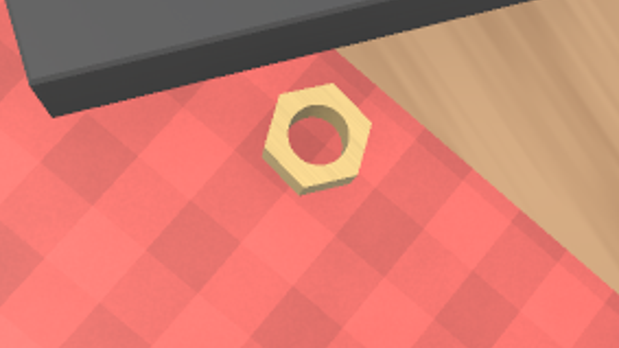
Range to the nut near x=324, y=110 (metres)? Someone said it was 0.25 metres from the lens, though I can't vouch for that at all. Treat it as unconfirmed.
0.183
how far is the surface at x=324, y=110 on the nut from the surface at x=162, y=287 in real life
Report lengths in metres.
0.048
